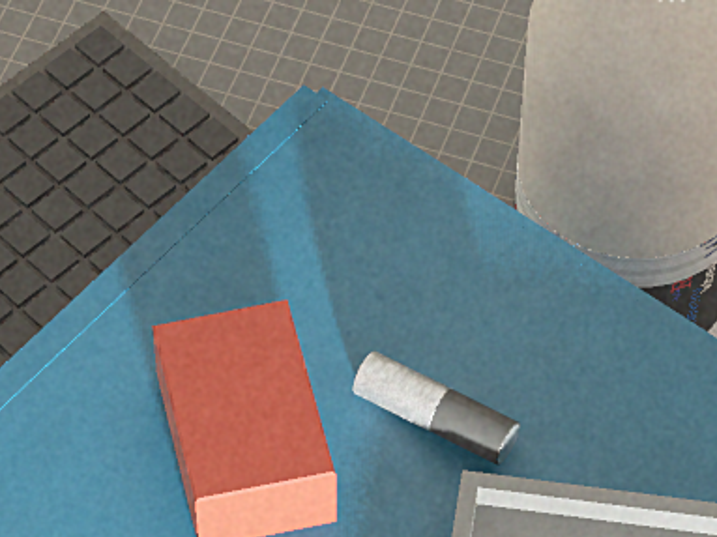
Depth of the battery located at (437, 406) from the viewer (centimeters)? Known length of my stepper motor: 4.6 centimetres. 86.1 centimetres.
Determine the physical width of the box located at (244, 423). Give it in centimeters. 4.3 centimetres.
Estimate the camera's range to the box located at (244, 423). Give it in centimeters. 84.4 centimetres.
